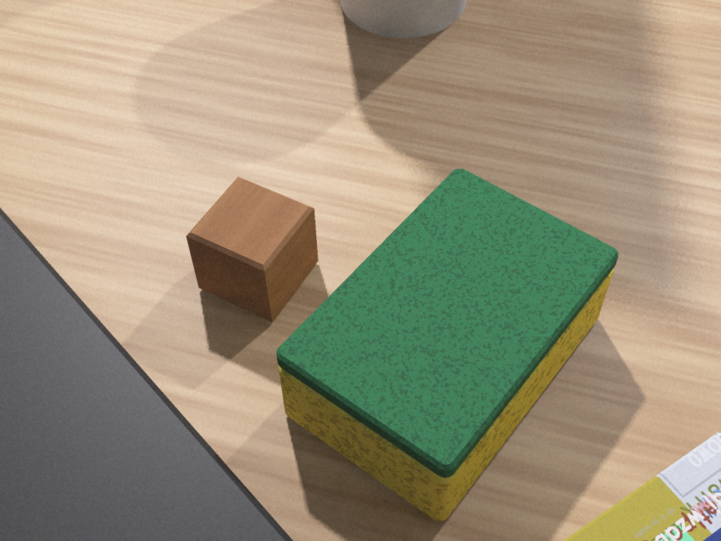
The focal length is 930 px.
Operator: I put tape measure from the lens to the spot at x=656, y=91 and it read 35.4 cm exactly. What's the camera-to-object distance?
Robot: 35.4 cm
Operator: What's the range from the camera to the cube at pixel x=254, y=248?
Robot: 27.2 cm
